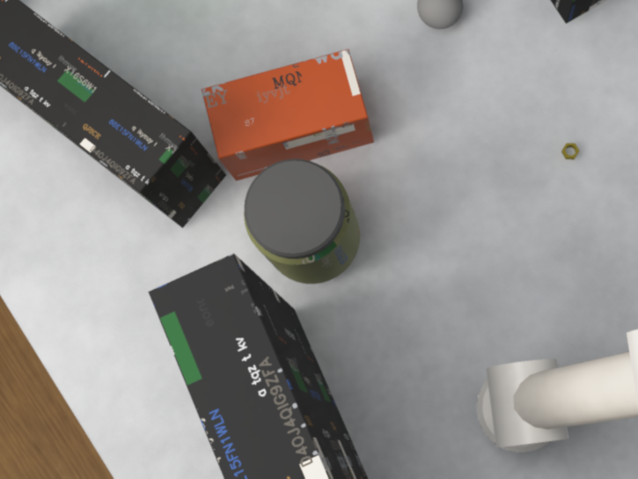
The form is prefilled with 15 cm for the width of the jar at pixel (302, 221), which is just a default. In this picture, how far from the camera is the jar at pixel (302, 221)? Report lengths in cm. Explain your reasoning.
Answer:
Physical size ≈ 7.6 cm
Edges: (255, 245), (348, 198)
Apparent size = √((348 − 255)² + (245 − 198)²) = 104 px
Focal length ≈ 1180 px
Depth = focal length × physical size ÷ apparent size = 1180 × 7.6 ÷ 104 = 86.2 cm
